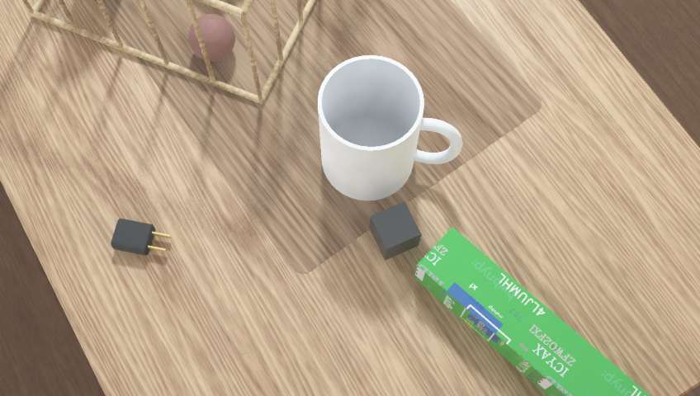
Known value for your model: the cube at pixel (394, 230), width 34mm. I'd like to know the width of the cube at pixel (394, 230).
34mm.
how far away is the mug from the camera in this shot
719mm.
